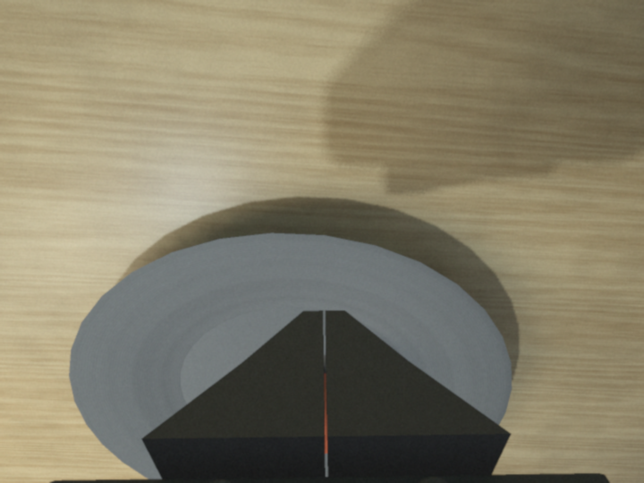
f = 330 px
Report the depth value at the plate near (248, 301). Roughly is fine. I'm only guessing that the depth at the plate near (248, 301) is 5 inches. The depth is 7 inches.
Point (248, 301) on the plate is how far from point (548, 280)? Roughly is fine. They're about 6 inches apart.
